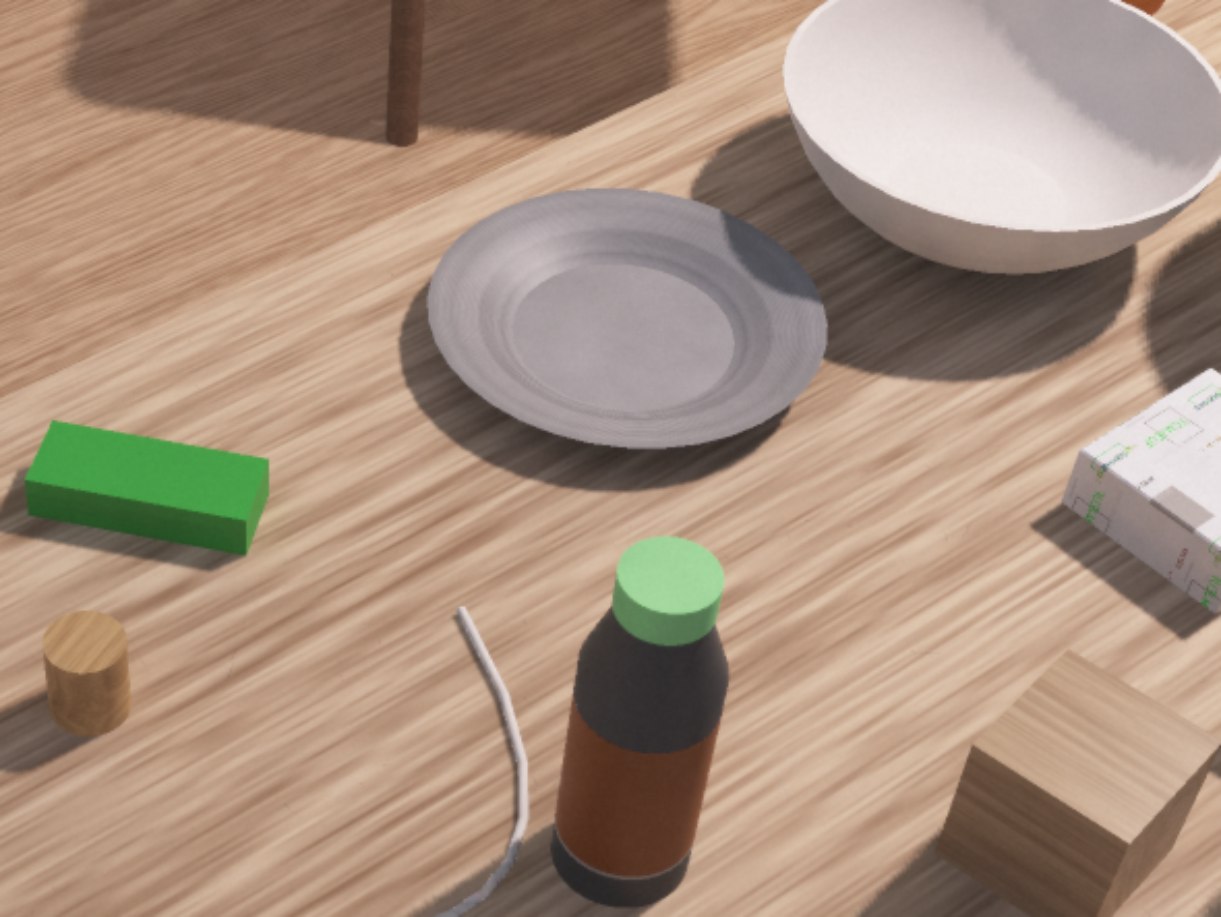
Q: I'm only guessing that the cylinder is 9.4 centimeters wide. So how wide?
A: 2.6 centimeters
